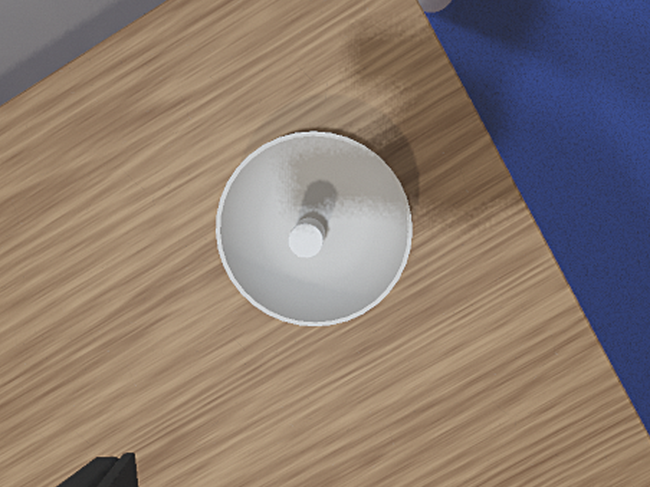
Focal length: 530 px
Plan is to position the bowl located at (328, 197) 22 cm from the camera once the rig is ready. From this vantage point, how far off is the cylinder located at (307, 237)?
37.6 cm

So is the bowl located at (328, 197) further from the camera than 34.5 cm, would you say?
yes

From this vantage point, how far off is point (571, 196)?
102.8 cm

